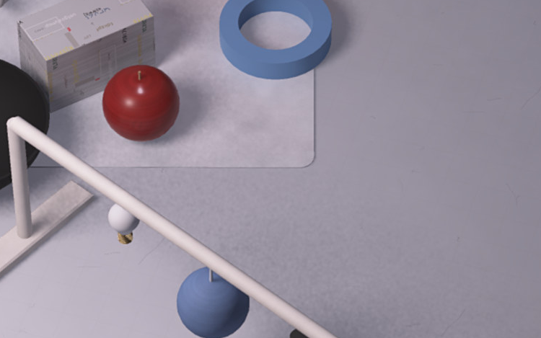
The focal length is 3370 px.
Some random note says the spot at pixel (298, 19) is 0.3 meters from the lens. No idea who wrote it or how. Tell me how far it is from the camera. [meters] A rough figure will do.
Approximately 3.4 meters.
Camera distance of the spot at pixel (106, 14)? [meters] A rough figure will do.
Approximately 3.3 meters.
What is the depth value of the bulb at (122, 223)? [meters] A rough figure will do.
Approximately 3.1 meters.
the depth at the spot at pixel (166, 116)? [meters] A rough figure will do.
Approximately 3.3 meters.
